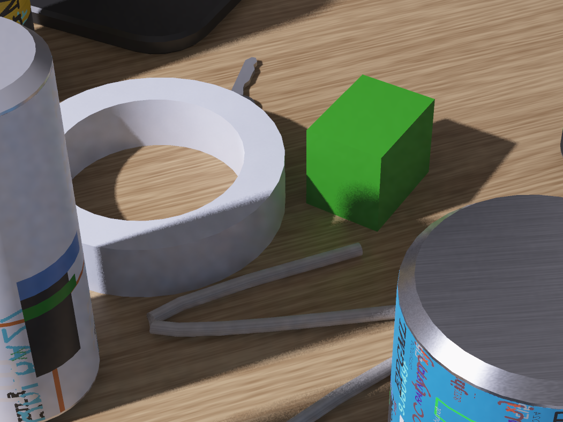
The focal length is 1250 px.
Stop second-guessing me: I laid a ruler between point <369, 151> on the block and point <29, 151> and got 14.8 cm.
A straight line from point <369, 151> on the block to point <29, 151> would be 14.8 cm long.
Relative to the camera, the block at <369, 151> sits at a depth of 43.8 cm.
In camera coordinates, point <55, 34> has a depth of 56 cm.
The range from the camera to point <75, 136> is 47.5 cm.
